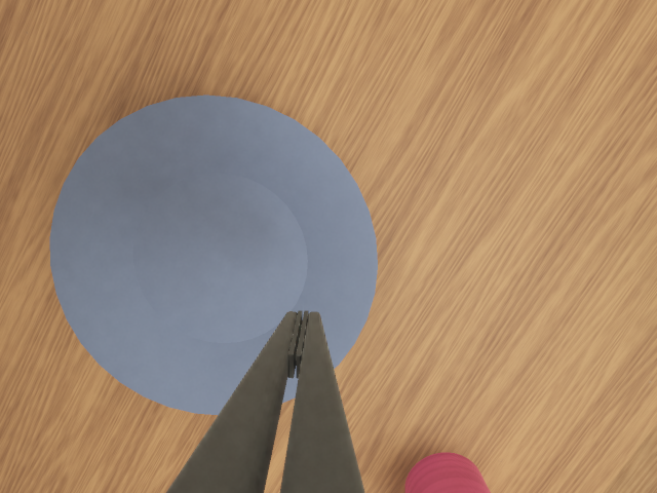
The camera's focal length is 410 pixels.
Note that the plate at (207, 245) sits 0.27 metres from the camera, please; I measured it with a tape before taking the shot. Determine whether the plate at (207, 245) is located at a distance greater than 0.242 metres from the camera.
Yes
